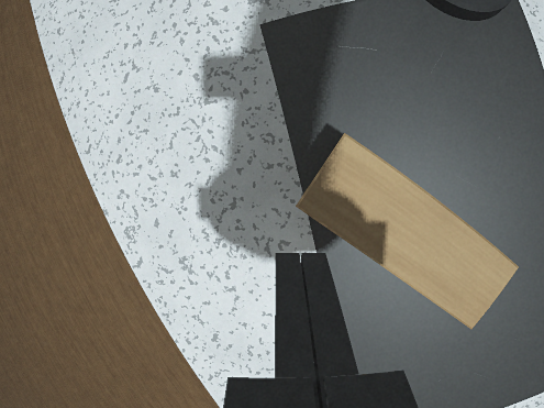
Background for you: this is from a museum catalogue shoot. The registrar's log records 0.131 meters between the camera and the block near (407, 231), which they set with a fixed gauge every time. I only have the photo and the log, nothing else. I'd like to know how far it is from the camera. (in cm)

13.1 cm

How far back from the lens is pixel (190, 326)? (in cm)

20.1 cm

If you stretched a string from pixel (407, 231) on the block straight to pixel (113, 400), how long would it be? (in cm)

142.5 cm

